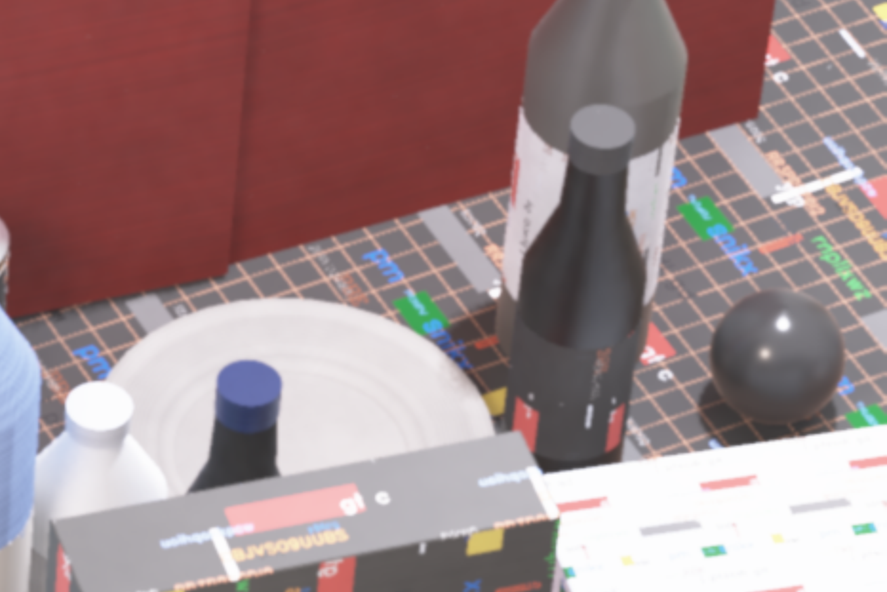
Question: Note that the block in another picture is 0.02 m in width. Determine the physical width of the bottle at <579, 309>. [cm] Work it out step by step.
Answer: Distance ≈ 368.7 cm
Endpoints: (520, 283), (643, 298)
Size in pixels = √((643 - 520)² + (298 - 283)²) = 124 px
Focal length ≈ 7800 px
Physical size = distance · size in pixels / focal length = 368.7 · 124 / 7800 = 5.9 cm
